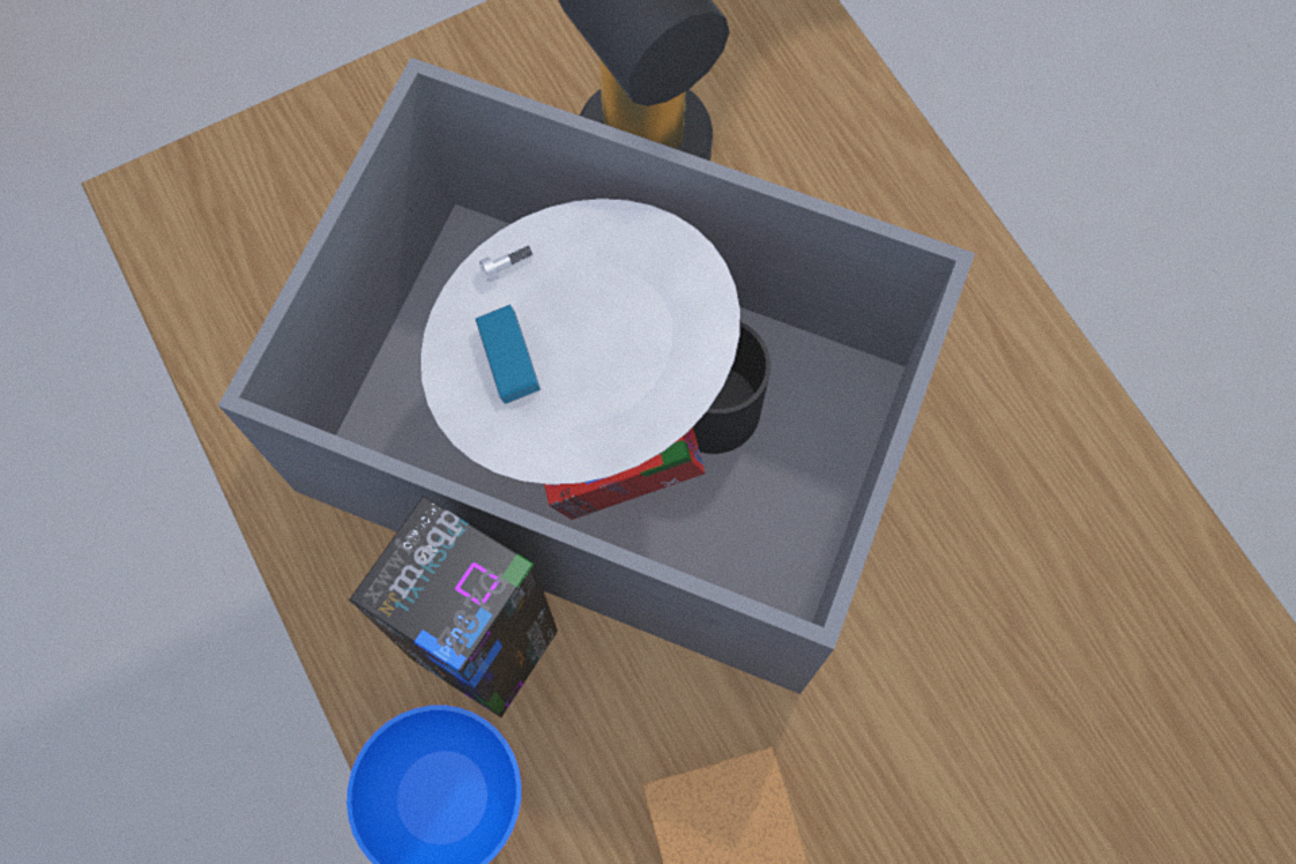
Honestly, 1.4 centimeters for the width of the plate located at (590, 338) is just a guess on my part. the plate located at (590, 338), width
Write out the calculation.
Distance from the camera ≈ 78.9 cm
Opposite edges: (426, 400), (734, 282)
Size in the image = √((734 - 426)² + (400 - 282)²) = 330 px
Focal length ≈ 1270 px
True size = distance from the camera × size in the image / focal length = 78.9 × 330 / 1270 = 20.5 cm
